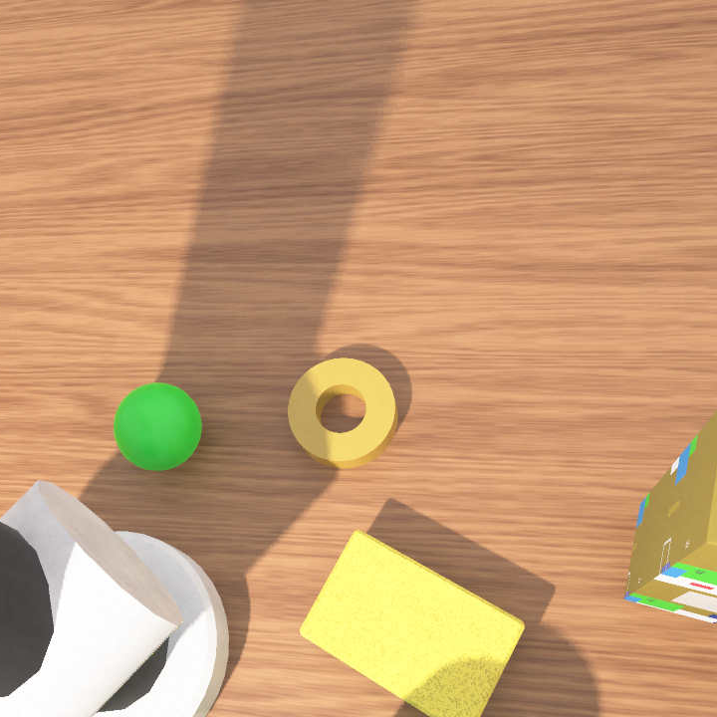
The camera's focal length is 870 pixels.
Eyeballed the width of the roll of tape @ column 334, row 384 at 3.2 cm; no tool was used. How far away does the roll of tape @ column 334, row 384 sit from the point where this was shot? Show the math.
Real span ≈ 7.0 cm
Endpoints: (304, 374), (382, 451)
Span in pixels = sqrt((382 - 304)^2 + (451 - 374)^2) = 110 px
Distance = focal length * real span / span in pixels = 870 * 7.0 / 110 = 55.4 cm
